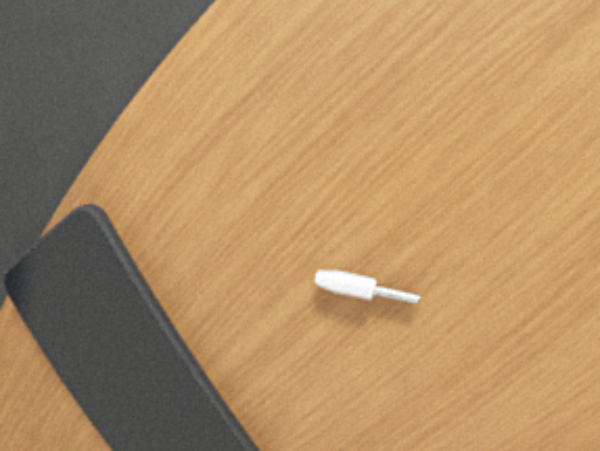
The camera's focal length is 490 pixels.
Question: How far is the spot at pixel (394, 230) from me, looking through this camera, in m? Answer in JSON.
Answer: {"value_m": 0.18}

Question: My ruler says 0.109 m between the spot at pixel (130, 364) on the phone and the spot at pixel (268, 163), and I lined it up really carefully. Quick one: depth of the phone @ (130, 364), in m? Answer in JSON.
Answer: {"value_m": 0.206}

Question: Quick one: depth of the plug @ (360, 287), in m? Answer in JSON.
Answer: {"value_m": 0.178}

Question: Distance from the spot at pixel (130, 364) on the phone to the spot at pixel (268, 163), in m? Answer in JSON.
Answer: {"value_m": 0.109}

